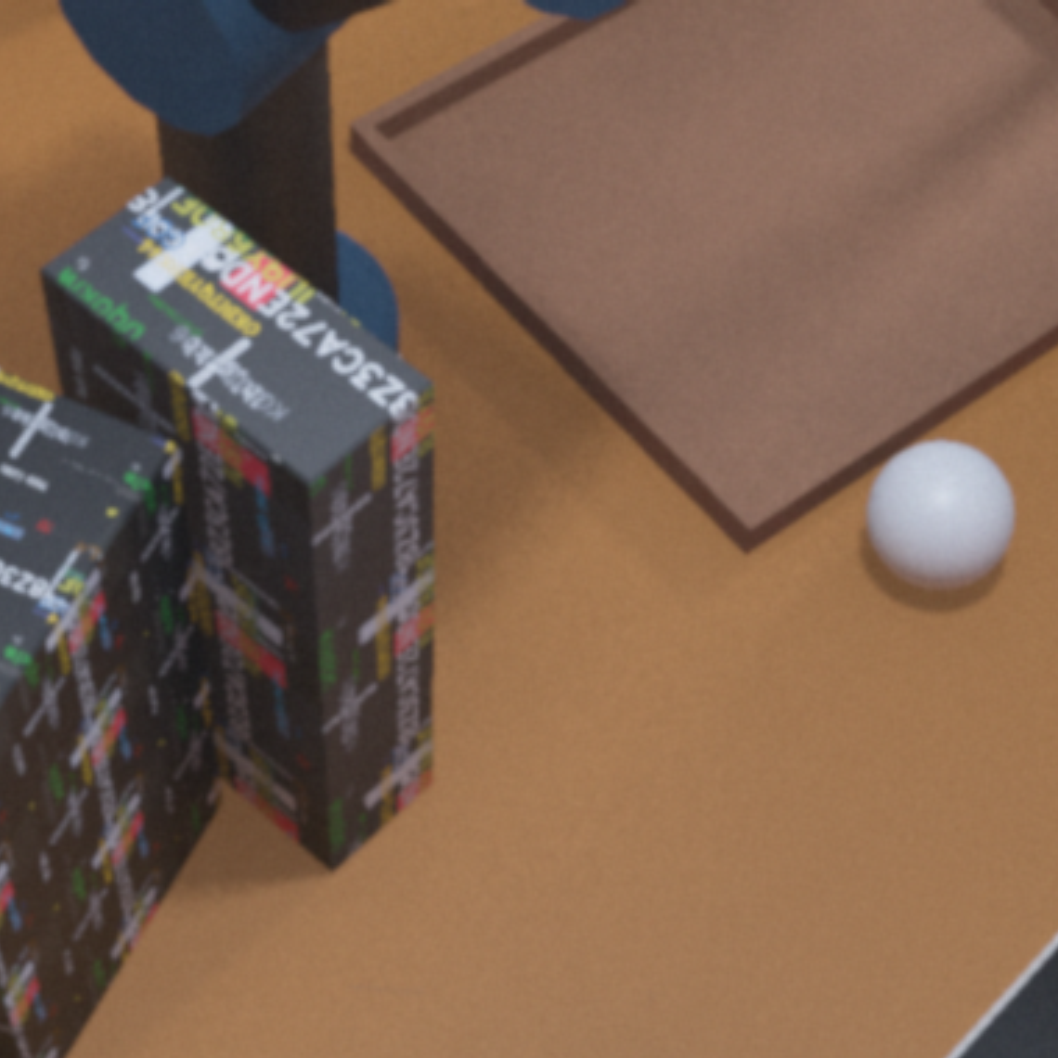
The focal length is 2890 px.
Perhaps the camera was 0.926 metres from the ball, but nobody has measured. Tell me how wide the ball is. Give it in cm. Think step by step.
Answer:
Depth ≈ 82.7 cm
Endpoints: (867, 516), (1012, 516)
Apparent size = 1012 - 867 = 145 px
Actual size = depth × apparent size / focal length = 82.7 × 145 / 2890 = 4.1 cm
